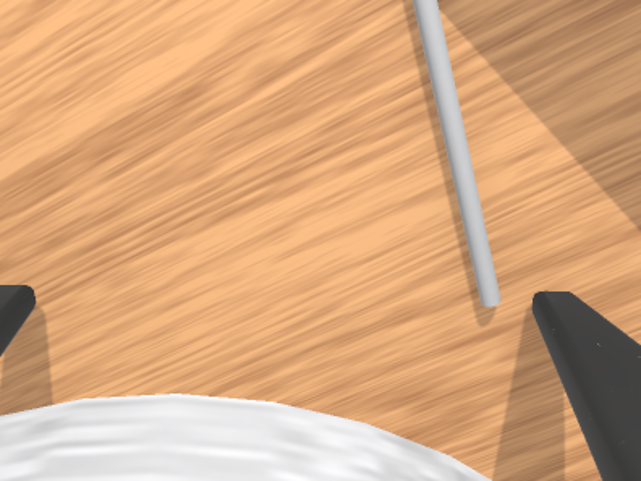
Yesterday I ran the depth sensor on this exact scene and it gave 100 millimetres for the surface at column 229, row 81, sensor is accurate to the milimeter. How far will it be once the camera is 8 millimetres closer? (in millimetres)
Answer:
That comes to 92 millimetres.
